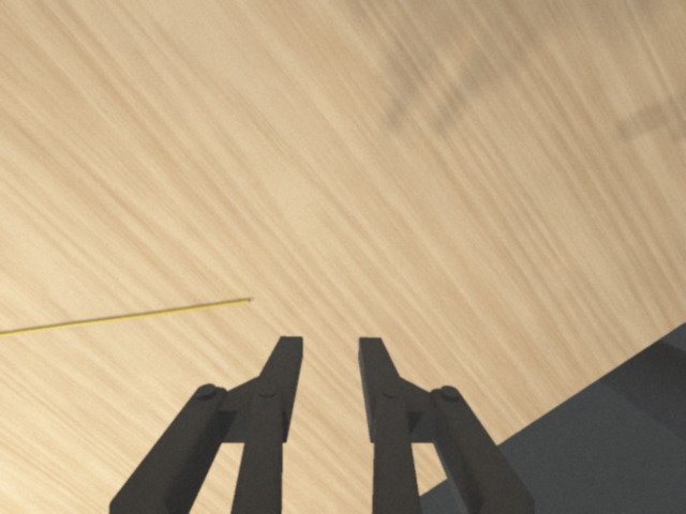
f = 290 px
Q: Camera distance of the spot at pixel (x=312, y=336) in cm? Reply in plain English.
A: It's about 23.5 cm away.
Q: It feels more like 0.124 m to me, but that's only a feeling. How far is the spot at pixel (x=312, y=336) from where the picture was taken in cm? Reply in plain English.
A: Roughly 23.5 cm from the viewpoint.
